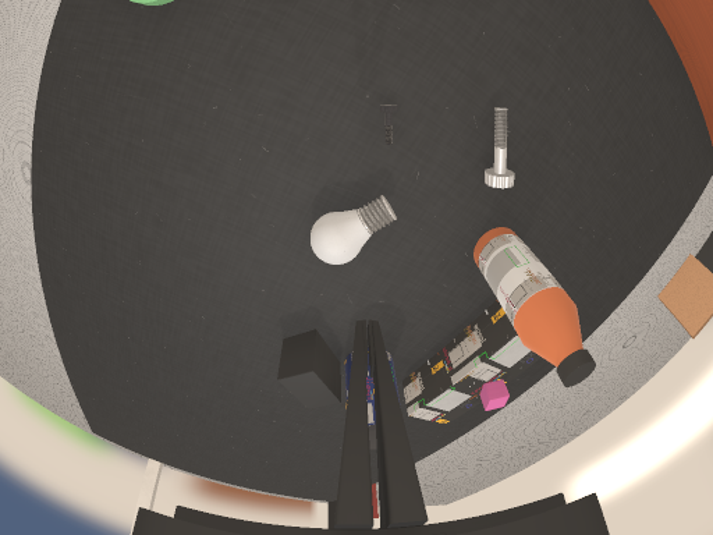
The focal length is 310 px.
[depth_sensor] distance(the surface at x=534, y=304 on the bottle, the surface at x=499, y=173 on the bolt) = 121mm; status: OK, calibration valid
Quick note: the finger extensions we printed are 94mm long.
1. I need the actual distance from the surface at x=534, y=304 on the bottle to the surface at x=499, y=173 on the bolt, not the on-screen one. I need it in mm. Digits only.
121
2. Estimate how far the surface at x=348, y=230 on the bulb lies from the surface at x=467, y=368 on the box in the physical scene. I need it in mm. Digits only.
235
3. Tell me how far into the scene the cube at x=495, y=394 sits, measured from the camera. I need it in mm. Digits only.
351
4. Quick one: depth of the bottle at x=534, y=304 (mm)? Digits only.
220
